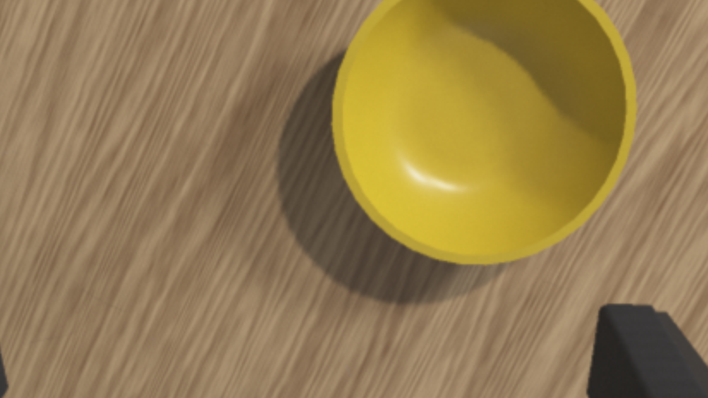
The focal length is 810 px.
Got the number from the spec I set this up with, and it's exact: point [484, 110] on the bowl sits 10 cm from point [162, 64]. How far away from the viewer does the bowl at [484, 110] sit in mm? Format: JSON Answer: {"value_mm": 250}
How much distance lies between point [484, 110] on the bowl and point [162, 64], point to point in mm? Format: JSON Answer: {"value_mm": 100}
